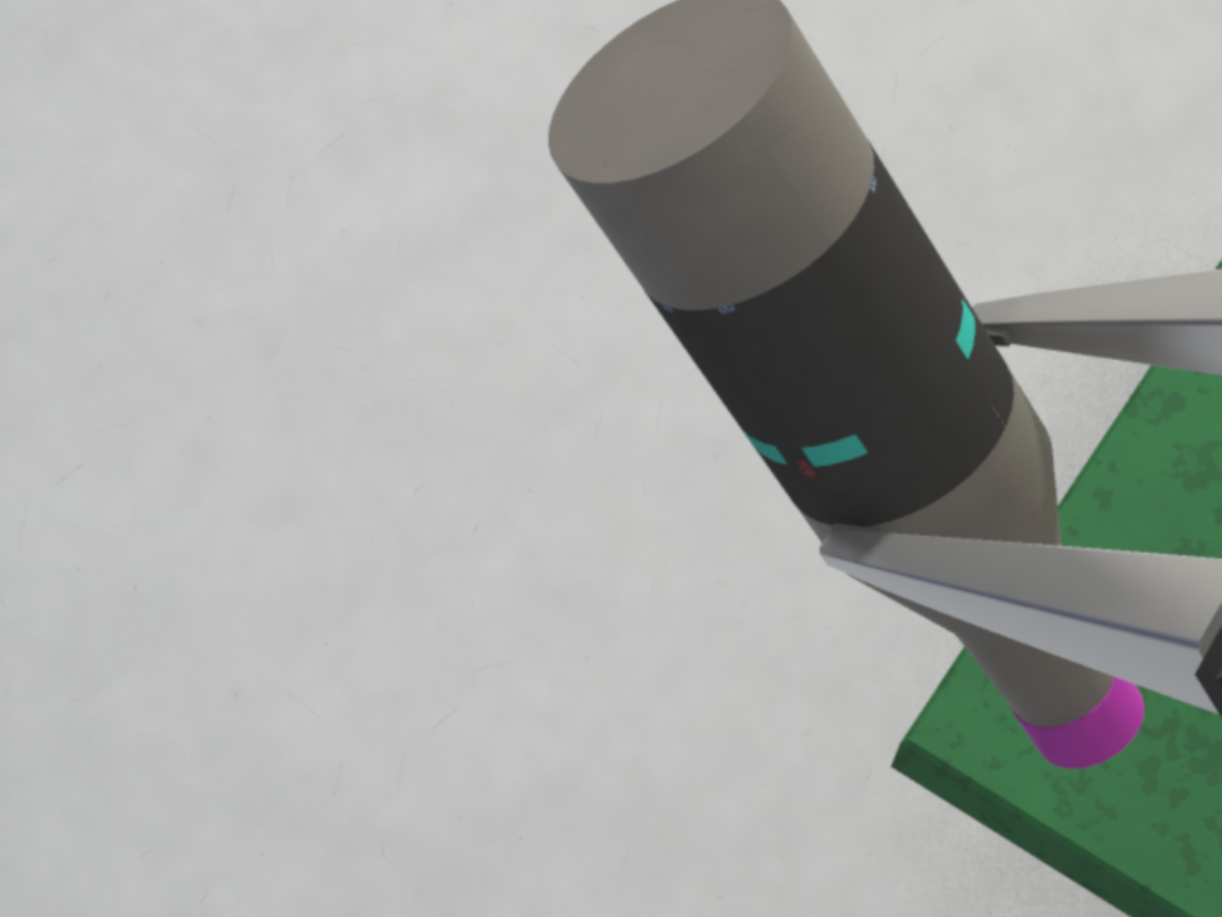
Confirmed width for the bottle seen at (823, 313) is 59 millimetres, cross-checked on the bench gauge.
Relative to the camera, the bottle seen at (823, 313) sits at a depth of 689 millimetres.
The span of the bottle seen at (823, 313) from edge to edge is 59 millimetres.
